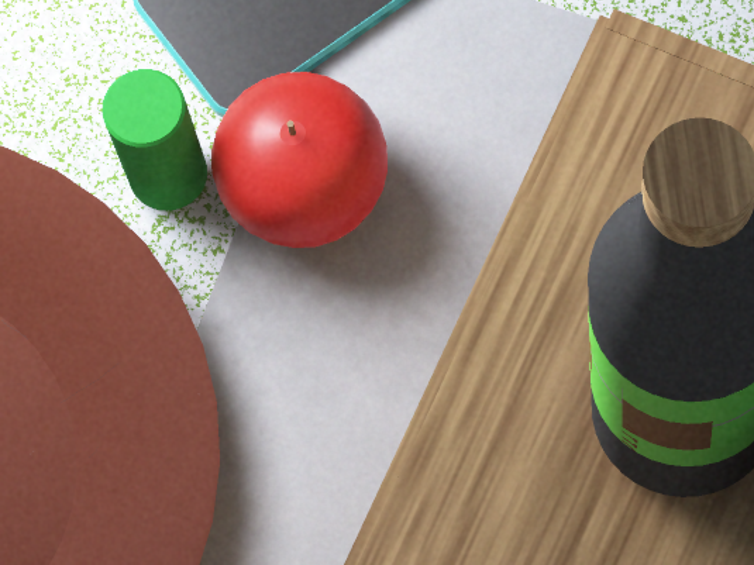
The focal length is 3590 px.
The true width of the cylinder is 0.029 meters.
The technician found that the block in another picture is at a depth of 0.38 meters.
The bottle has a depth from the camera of 0.984 meters.
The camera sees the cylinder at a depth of 1.303 meters.
